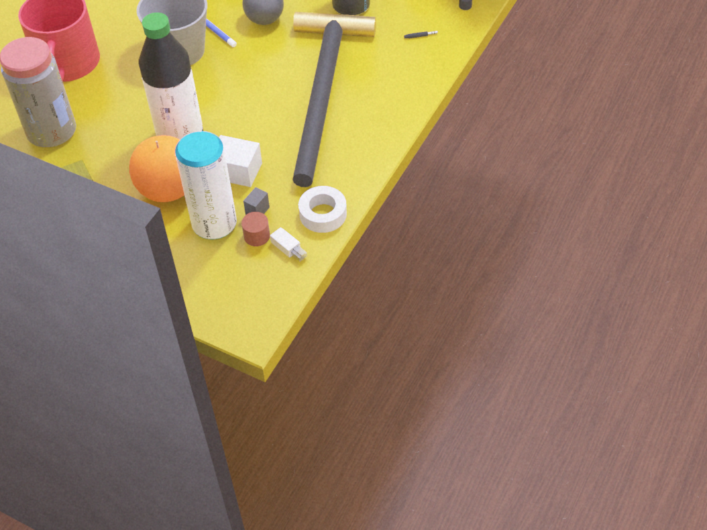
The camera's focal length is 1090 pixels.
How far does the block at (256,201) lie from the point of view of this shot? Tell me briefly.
It's roughly 1.29 meters from the lens.

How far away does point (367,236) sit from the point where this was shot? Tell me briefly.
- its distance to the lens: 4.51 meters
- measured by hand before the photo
It's 4.51 meters away.

